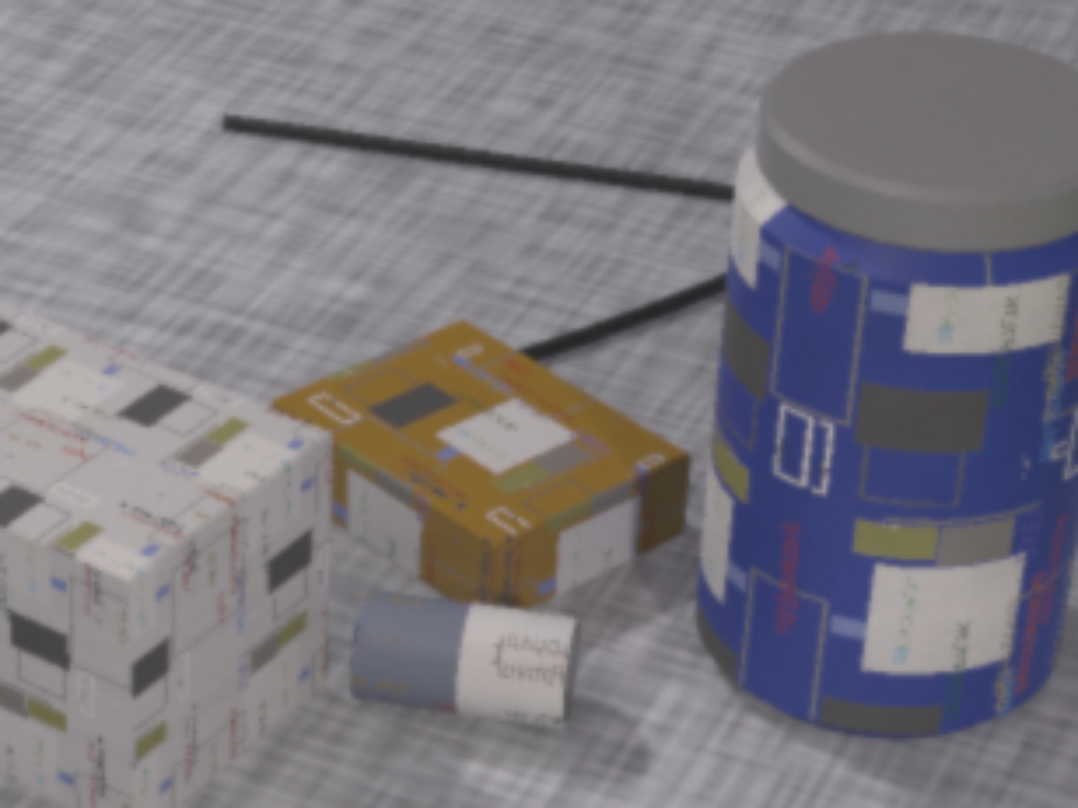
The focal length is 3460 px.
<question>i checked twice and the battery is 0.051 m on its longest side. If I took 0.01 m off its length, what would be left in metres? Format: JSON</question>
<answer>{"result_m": 0.041}</answer>
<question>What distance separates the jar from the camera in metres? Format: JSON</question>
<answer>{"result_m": 0.734}</answer>
